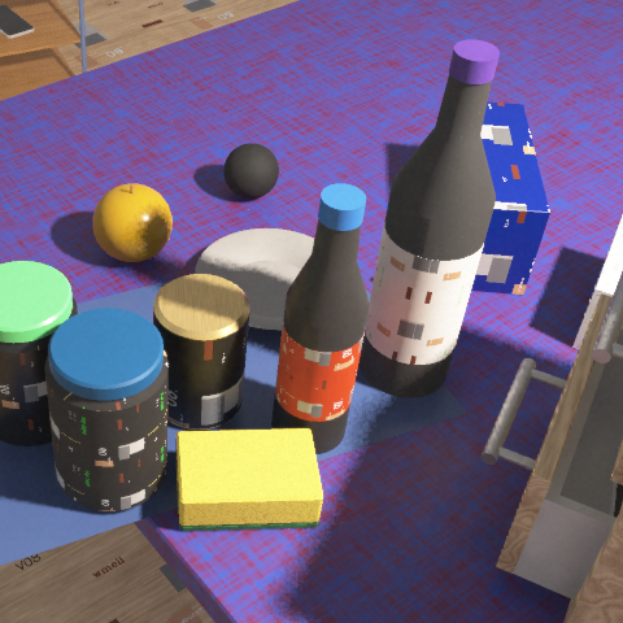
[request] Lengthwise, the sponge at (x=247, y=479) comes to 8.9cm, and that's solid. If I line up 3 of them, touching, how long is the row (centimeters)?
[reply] 26.7cm
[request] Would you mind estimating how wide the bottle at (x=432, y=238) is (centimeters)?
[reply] 6.1cm
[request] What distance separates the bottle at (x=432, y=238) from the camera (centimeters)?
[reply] 63.2cm
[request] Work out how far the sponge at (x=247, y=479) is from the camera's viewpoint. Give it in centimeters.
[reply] 63.5cm
